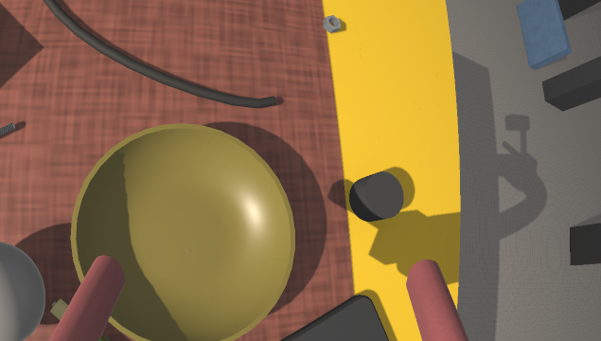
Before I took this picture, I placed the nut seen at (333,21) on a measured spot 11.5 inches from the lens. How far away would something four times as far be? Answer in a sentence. It works out to 46 inches.
